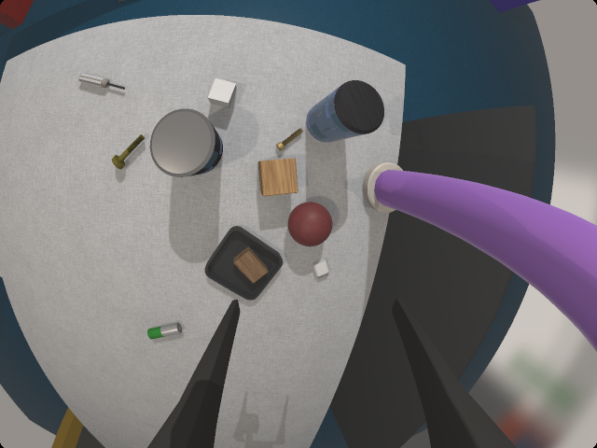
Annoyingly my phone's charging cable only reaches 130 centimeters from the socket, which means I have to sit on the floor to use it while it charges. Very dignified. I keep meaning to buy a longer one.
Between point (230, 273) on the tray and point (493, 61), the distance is 278.1 centimeters.
